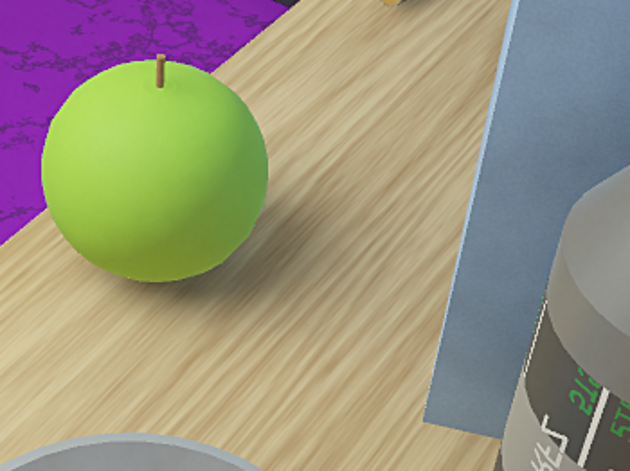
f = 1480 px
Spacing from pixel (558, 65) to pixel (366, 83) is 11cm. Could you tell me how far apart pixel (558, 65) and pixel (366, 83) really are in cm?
11
